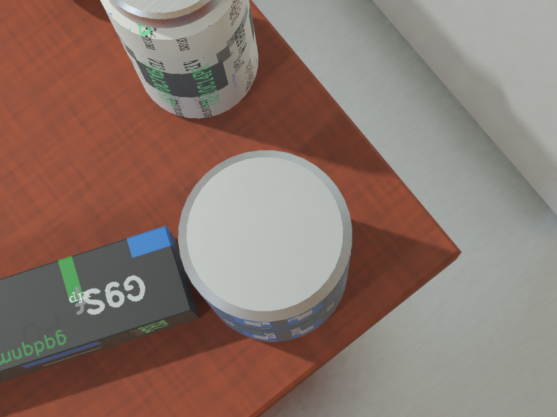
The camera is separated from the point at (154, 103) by 64 centimetres.
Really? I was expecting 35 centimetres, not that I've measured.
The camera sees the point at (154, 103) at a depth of 64 centimetres.
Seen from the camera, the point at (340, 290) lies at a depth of 55.7 centimetres.
